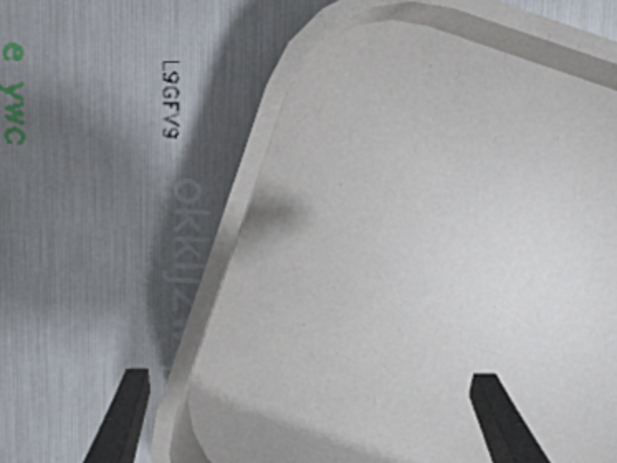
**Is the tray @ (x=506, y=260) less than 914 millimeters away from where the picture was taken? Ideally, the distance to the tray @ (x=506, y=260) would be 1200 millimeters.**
yes

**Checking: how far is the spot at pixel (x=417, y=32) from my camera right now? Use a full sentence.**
Measured from the camera, the spot at pixel (x=417, y=32) is 205 millimeters away.

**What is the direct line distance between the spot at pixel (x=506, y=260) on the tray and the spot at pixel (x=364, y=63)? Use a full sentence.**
In the real scene, the spot at pixel (x=506, y=260) on the tray and the spot at pixel (x=364, y=63) are separated by 93 millimeters, point to point.

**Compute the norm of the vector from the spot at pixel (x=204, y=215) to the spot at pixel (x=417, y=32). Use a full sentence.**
The 3D distance between the spot at pixel (x=204, y=215) and the spot at pixel (x=417, y=32) comes to 107 millimeters.

